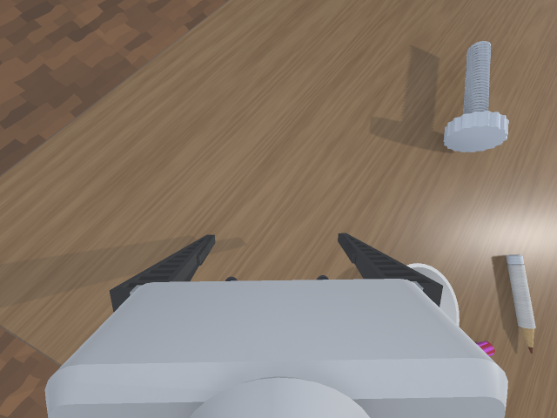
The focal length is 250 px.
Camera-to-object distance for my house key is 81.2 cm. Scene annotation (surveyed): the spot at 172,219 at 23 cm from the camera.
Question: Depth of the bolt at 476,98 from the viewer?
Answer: The z-distance from the camera to the bolt at 476,98 is 32 cm.

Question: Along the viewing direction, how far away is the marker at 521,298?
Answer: The camera is separated from the marker at 521,298 by 32.8 cm.

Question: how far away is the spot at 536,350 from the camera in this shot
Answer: The scene depth at the spot at 536,350 is 33.9 cm.

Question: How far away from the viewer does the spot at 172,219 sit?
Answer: Measured from the camera, the spot at 172,219 is 23 cm away.

